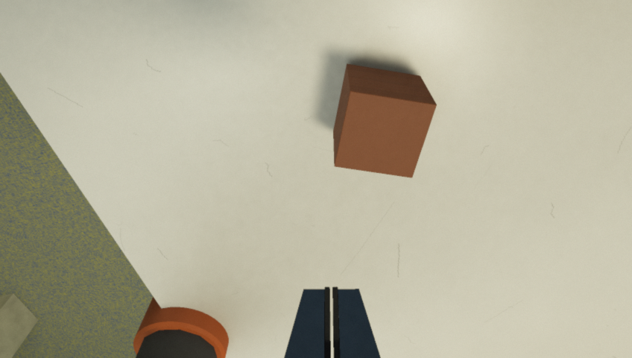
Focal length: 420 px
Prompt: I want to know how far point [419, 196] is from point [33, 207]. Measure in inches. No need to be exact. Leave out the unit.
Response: 51

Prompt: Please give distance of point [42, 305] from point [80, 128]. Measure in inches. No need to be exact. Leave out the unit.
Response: 59

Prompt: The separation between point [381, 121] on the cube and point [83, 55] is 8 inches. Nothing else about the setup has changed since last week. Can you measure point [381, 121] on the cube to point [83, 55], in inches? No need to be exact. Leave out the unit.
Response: 8

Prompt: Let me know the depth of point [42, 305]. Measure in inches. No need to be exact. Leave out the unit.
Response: 60

